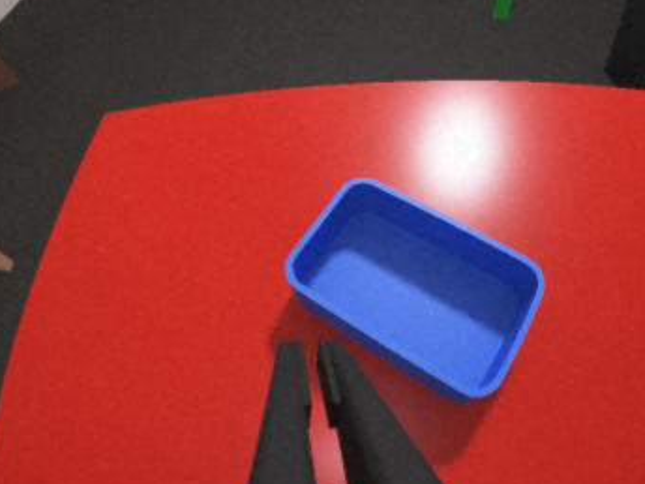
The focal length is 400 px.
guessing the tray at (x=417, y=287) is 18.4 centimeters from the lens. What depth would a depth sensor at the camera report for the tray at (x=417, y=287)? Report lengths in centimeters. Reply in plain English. The tray at (x=417, y=287) sits 20.8 centimetres from the camera.
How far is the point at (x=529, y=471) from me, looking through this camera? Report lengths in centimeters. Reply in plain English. The camera is separated from the point at (x=529, y=471) by 15.7 centimetres.
